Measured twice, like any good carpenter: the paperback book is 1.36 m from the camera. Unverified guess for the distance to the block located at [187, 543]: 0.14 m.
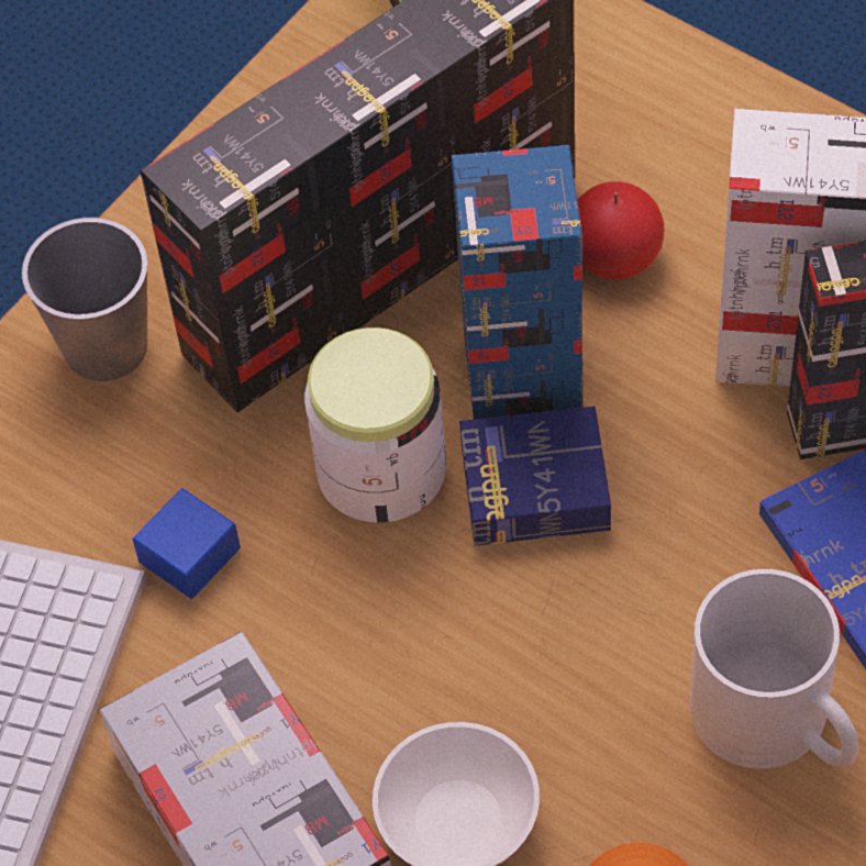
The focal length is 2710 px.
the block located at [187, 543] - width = 0.05 m.
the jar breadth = 0.08 m.
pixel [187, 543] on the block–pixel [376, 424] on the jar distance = 0.15 m.
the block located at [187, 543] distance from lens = 1.68 m.
